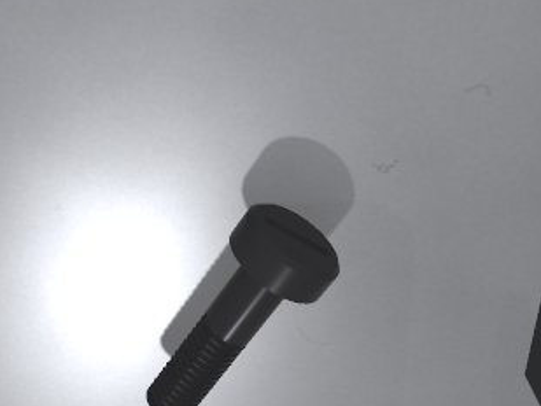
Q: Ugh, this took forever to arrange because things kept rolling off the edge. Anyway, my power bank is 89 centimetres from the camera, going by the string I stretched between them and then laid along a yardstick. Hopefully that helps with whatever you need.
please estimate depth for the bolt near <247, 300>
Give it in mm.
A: About 148 millimetres.
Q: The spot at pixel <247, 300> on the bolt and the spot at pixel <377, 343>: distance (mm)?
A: Just about 35 millimetres.
